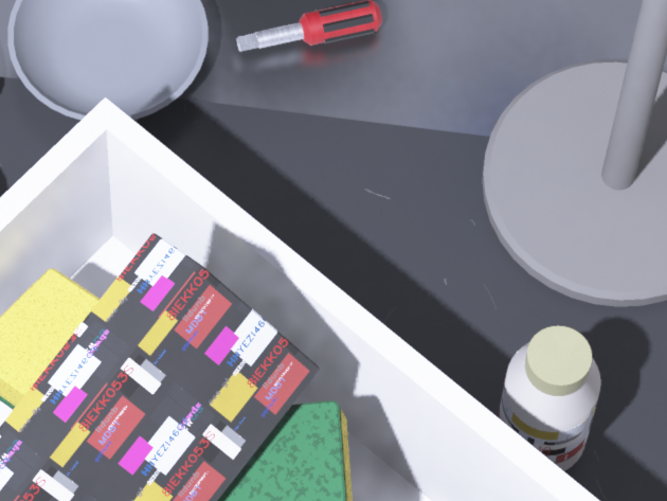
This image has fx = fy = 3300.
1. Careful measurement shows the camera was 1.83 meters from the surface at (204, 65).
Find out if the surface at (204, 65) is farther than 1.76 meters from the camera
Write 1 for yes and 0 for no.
1
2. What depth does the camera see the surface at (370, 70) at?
Depth: 1.83 meters.
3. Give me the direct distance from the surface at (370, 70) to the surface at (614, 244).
Straight line: 0.17 meters.
